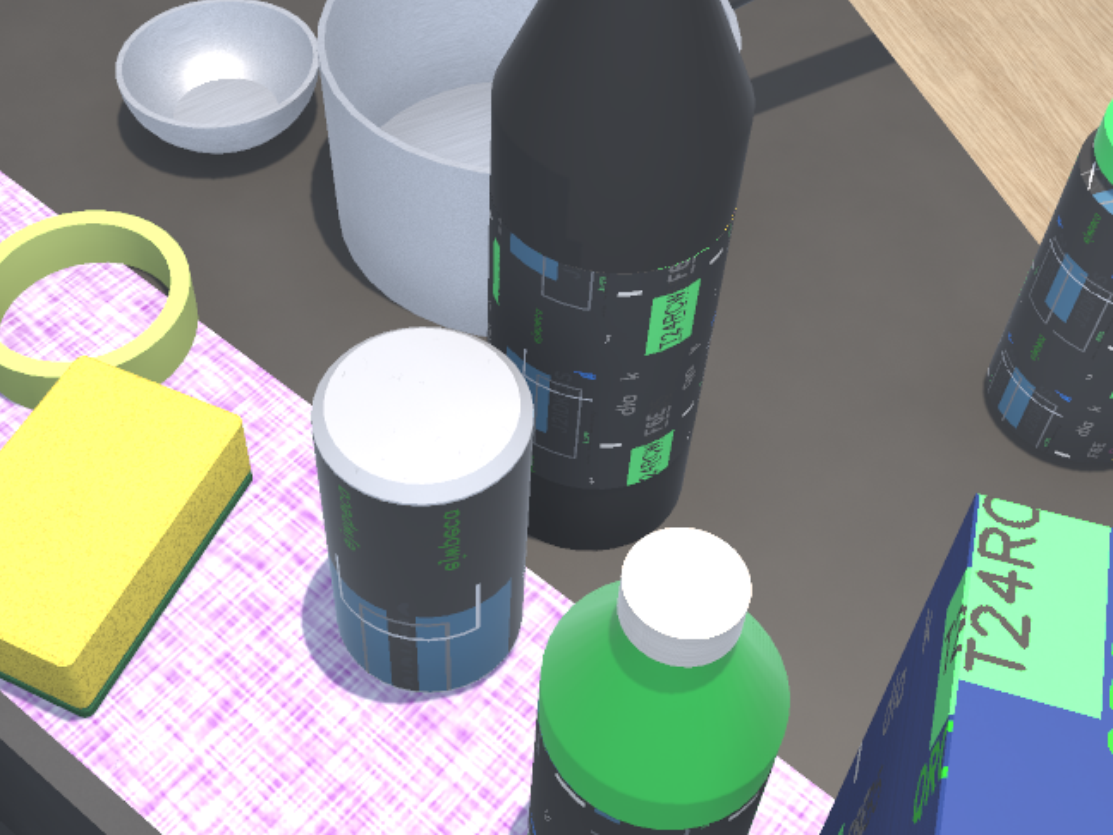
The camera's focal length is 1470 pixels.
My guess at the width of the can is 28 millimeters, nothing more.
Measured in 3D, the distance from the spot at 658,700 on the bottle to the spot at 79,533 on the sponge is 232 millimeters.
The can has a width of 62 millimeters.
